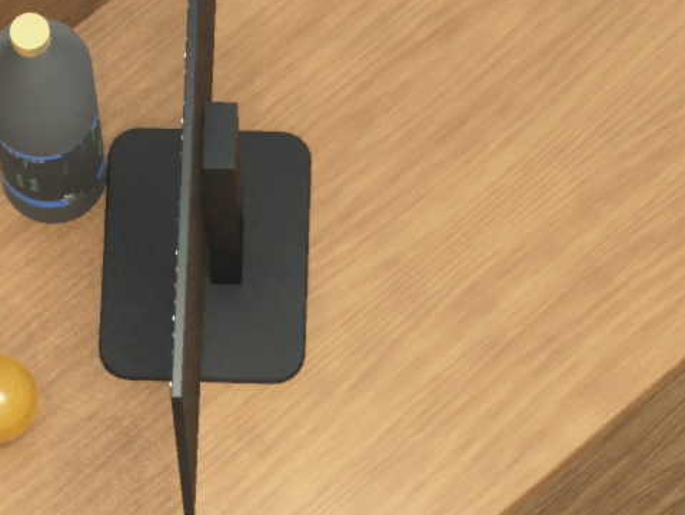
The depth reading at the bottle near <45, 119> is 3.19 metres.
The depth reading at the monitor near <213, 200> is 3.19 metres.
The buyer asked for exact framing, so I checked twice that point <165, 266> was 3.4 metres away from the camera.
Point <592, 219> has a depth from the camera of 3.43 metres.
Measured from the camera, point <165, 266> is 3.4 metres away.
